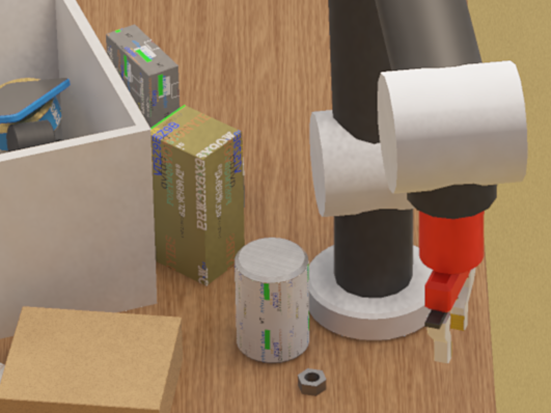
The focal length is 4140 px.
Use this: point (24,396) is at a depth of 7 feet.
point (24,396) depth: 7 feet.
